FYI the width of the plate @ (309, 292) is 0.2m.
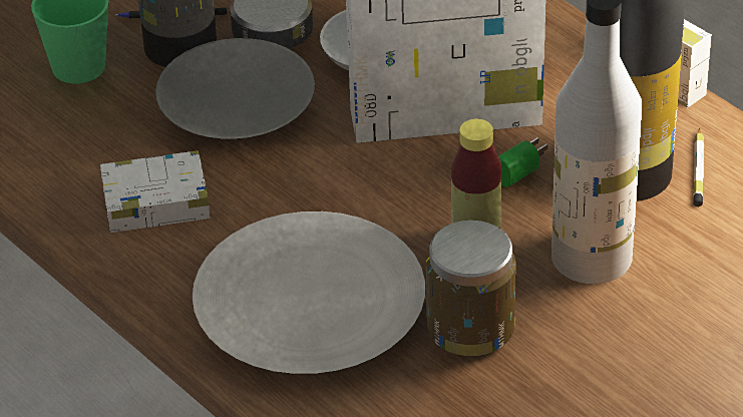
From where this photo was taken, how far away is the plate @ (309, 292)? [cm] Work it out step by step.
Real size = 20.0 cm (your figure)
Opposite edges: (193, 292), (424, 292)
Apparent size = 424 − 193 = 231 px
Focal length ≈ 2390 px
Distance from the camera = focal length × real size ÷ apparent size = 2390 × 20.0 ÷ 231 = 206.9 cm
